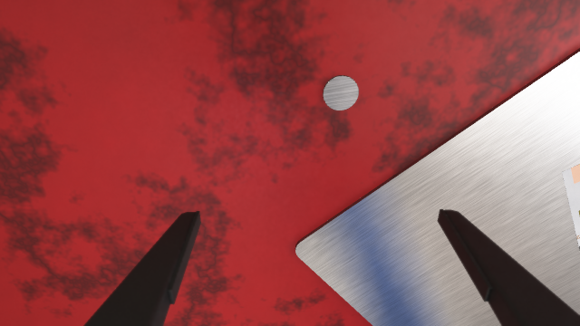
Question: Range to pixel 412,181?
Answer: Approximately 0.259m

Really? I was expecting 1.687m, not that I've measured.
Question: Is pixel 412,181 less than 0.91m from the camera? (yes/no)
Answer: Yes

